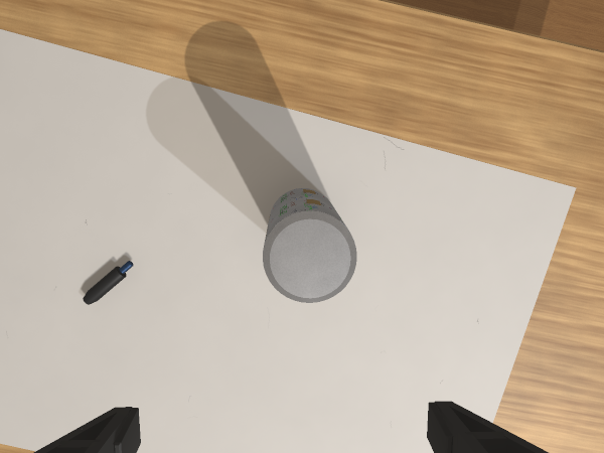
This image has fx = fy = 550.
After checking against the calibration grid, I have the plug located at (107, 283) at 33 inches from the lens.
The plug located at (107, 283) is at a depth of 33 inches.
